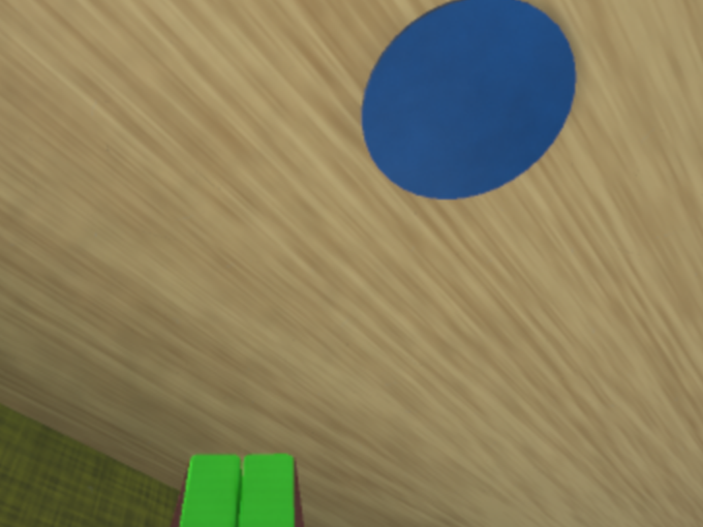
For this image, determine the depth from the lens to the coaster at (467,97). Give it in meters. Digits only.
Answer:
0.27
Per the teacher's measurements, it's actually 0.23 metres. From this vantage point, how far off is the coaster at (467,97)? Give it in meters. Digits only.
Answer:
0.23
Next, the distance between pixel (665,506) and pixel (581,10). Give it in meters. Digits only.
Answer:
0.45
